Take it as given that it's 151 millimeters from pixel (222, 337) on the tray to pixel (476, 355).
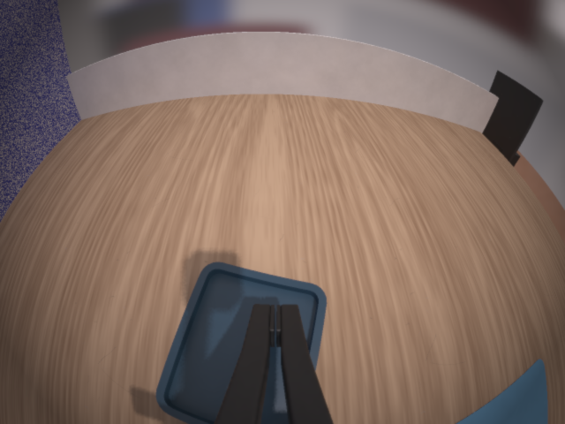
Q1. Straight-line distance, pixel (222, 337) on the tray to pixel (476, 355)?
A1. 151 millimeters

